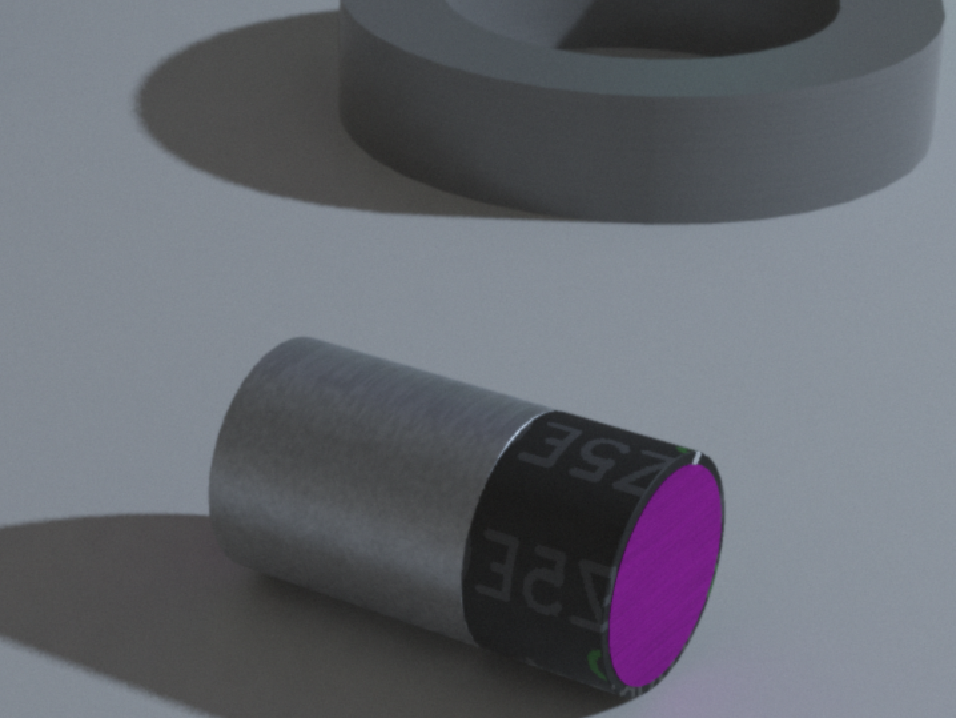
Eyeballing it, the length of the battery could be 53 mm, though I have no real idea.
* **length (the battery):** 68 mm
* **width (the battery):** 32 mm
